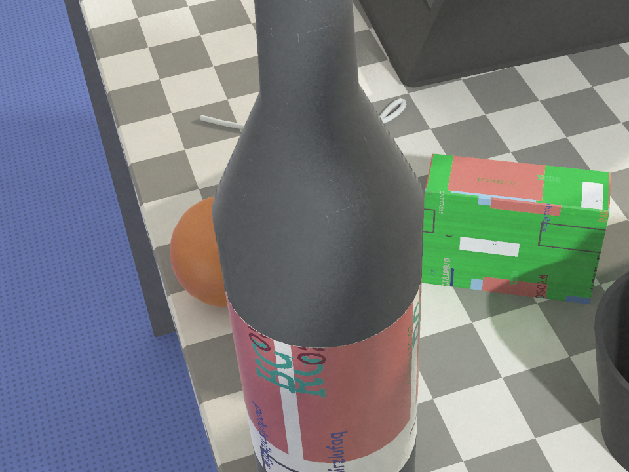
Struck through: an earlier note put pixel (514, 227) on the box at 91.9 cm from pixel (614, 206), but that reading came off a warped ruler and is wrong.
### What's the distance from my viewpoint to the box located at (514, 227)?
54.2 cm.

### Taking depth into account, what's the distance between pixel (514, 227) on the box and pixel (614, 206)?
11.1 cm.

